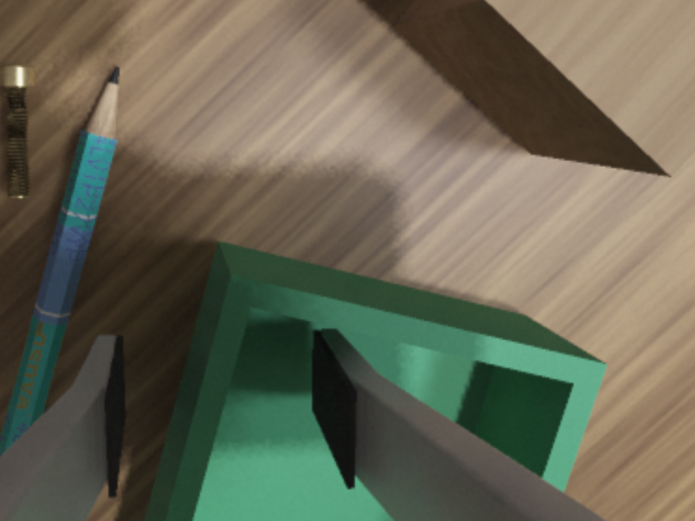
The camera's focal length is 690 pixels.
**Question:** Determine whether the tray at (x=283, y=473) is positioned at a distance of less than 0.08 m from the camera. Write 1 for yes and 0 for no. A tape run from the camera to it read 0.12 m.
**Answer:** 0

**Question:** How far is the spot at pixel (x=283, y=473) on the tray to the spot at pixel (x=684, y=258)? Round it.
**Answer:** approx. 0.08 m

